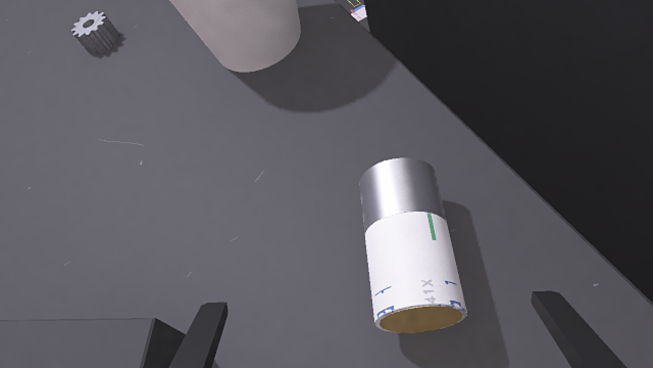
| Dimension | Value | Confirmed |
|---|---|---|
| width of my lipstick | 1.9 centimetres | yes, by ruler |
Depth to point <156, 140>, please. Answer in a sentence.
It's 27.5 centimetres away.
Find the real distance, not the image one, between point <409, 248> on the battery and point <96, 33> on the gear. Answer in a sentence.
That's roughly 28.1 centimetres.
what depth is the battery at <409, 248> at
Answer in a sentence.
The battery at <409, 248> sits about 16.5 centimetres away.
